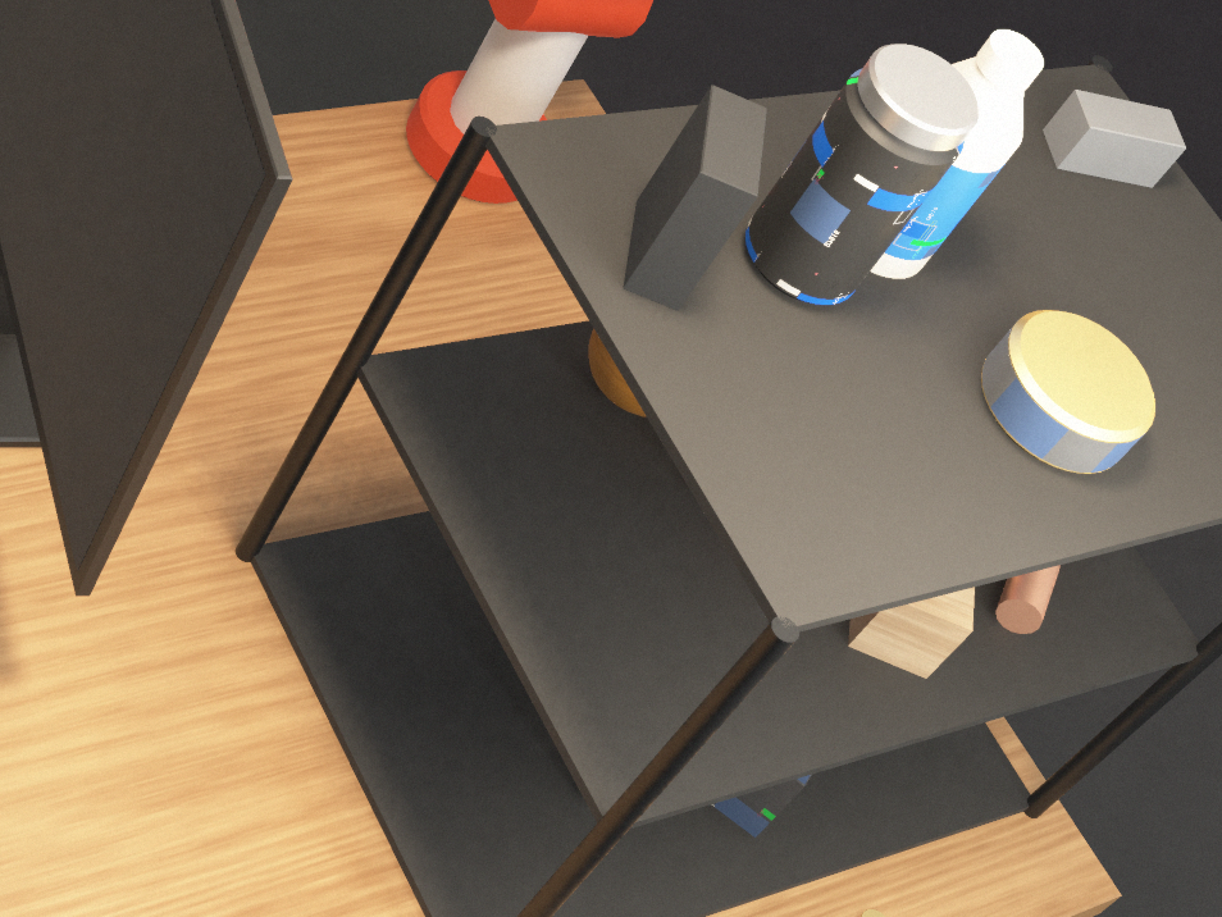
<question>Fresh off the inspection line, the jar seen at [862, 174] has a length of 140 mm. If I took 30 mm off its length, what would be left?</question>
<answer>110 mm</answer>
